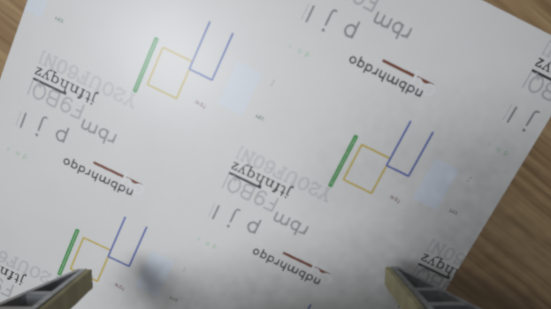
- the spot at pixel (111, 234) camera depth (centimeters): 14.4
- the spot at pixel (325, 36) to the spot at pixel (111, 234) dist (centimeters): 12.5
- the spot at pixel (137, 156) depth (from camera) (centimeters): 13.9
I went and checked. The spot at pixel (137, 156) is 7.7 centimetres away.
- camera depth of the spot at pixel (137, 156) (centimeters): 7.7
